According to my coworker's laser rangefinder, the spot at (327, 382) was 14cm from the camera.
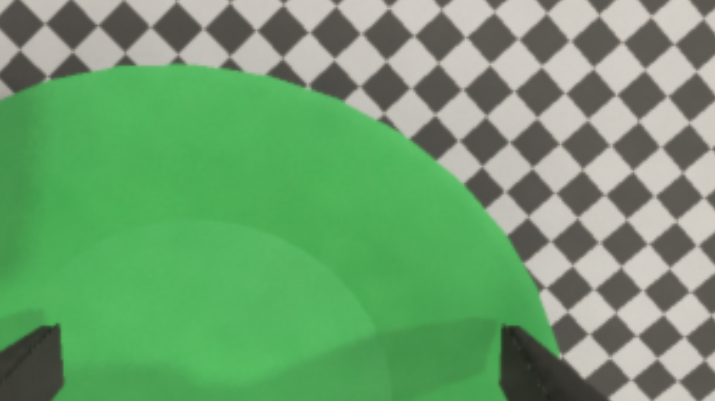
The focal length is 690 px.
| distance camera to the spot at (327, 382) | 14cm. |
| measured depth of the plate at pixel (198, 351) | 14cm. |
